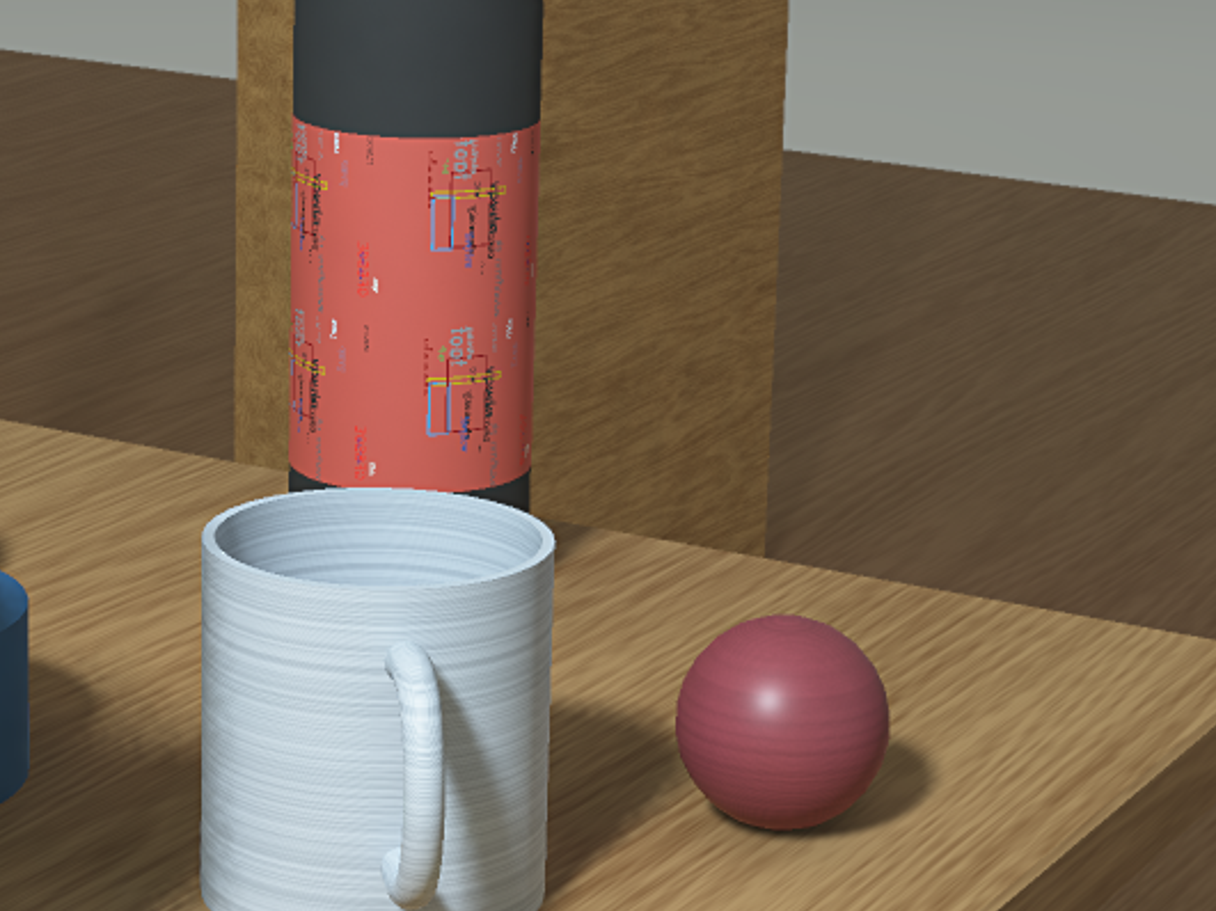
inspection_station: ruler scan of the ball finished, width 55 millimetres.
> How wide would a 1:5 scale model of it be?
11 millimetres
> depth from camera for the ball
1000 millimetres
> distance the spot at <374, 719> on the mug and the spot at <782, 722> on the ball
126 millimetres
